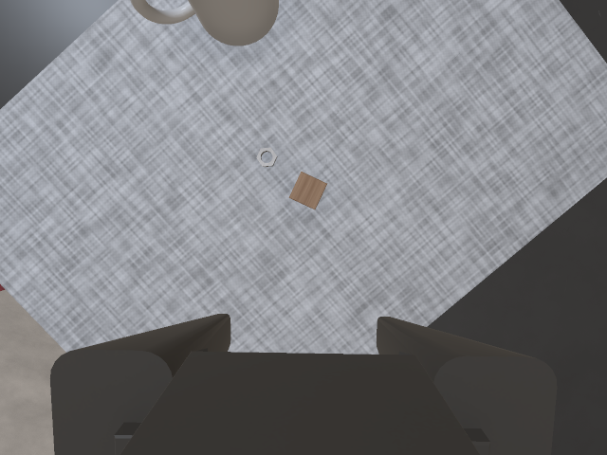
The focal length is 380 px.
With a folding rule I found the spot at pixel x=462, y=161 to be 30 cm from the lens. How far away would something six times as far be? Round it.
180 cm
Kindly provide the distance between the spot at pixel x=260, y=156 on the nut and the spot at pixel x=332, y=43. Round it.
10 cm
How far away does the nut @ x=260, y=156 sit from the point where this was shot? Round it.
29 cm
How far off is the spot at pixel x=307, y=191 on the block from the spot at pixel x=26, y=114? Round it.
22 cm
